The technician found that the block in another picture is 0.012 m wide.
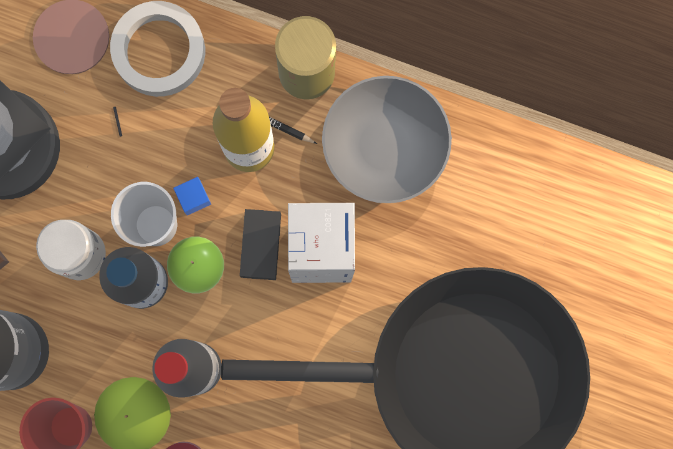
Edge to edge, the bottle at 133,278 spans 0.06 m.
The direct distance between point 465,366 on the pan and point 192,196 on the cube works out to 0.37 m.
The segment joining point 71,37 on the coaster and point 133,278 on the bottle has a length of 0.34 m.
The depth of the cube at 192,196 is 1.36 m.
